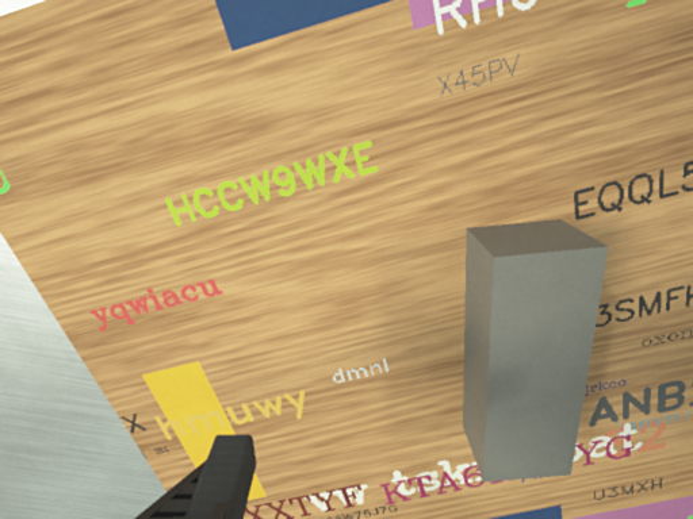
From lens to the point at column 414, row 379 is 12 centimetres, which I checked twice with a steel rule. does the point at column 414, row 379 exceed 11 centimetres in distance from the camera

Yes.

